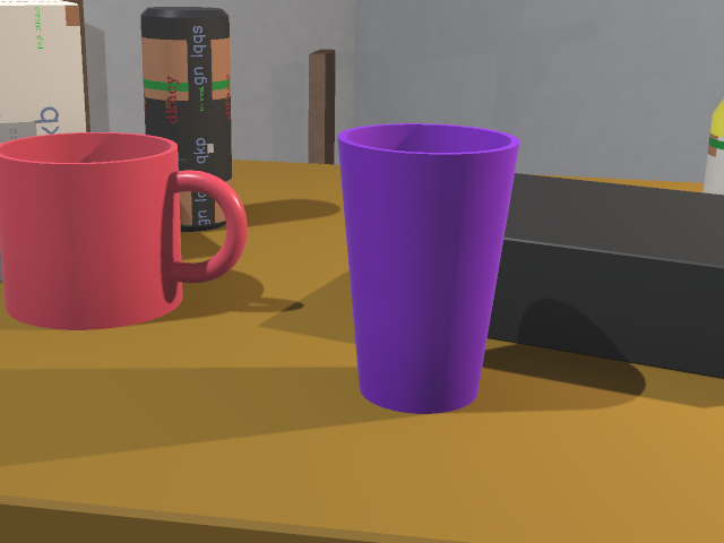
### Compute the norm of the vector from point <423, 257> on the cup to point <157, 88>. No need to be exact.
31 centimeters

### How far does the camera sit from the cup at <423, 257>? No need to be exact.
37 centimeters

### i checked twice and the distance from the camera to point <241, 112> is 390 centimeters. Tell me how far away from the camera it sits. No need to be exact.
390 centimeters

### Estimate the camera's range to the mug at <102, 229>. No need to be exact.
46 centimeters

